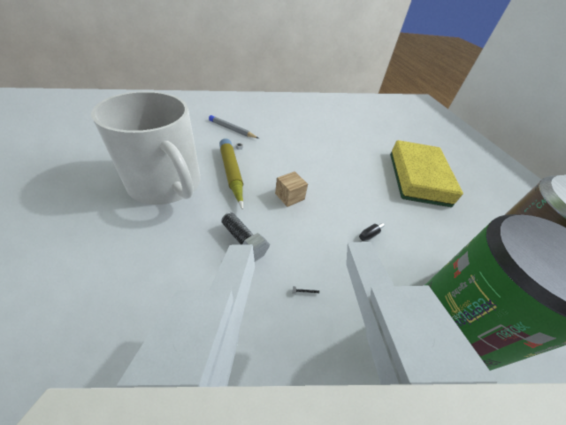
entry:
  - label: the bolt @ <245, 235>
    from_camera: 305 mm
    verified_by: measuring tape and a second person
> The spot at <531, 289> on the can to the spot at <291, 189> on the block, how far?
261 mm
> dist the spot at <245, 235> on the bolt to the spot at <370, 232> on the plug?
165 mm
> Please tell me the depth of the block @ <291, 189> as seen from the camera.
354 mm
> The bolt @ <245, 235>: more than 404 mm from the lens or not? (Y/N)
N
